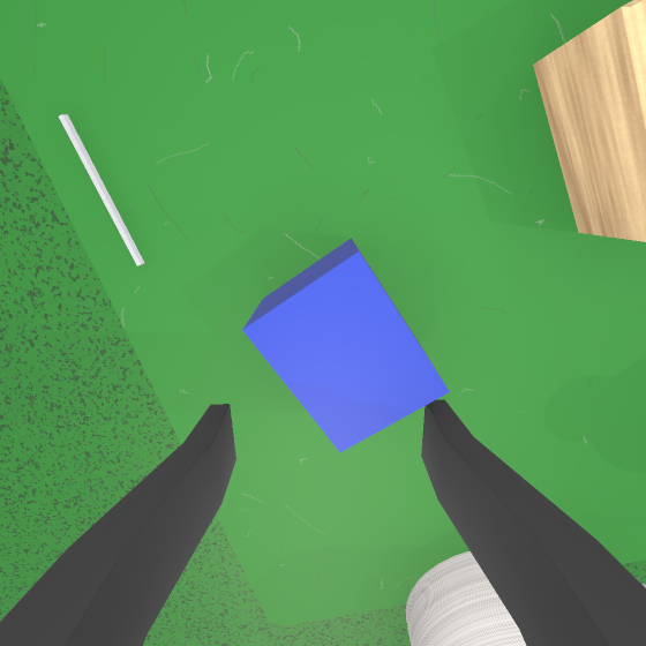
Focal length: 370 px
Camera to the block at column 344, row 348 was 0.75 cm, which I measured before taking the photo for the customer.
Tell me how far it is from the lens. It looks closer to 11.2 cm, so I'd double-check that 0.75 cm.
